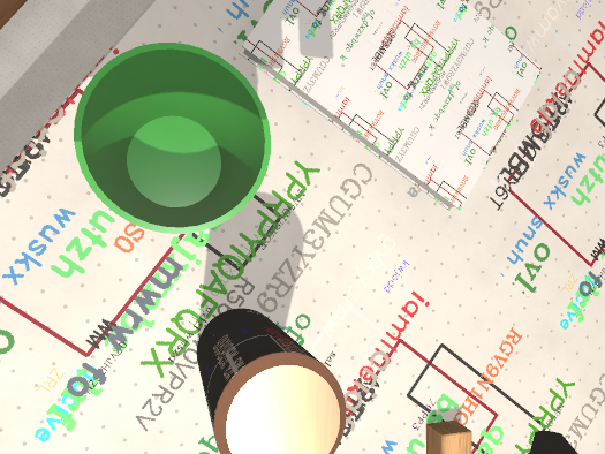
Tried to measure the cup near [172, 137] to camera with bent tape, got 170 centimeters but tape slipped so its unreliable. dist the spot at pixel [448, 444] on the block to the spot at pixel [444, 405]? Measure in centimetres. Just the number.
3.1
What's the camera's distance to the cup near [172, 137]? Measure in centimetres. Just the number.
31.4
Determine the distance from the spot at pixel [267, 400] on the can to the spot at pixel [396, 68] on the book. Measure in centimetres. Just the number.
23.6
